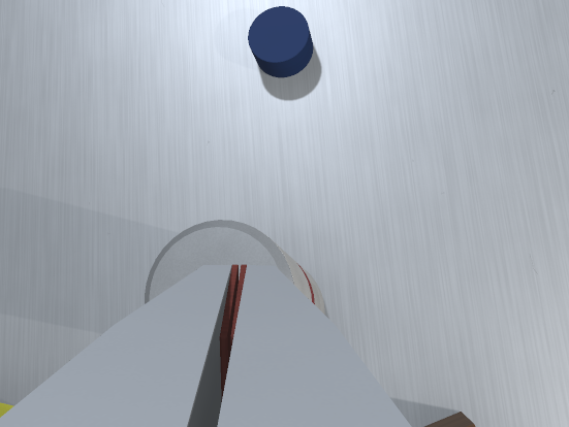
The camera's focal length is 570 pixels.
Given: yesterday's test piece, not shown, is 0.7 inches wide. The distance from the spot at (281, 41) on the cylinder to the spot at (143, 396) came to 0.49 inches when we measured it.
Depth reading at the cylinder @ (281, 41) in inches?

Around 14.5 inches.

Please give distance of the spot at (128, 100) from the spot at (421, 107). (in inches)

Roughly 8 inches.

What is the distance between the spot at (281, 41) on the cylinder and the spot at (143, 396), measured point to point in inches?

I think there's been a mix-up: it looks like 12.4 inches, not 0.49 inches.

